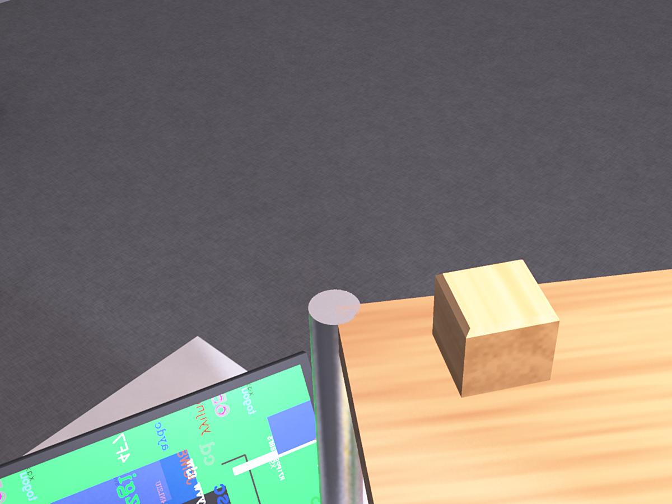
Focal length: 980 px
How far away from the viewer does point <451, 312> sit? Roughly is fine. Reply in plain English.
Approximately 23 centimeters.
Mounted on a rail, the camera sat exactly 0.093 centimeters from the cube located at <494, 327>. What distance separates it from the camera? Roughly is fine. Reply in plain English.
0.093 centimeters can't be right. It looks like about 23 centimeters.
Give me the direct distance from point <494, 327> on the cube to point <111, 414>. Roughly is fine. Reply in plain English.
Close to 90 centimeters.
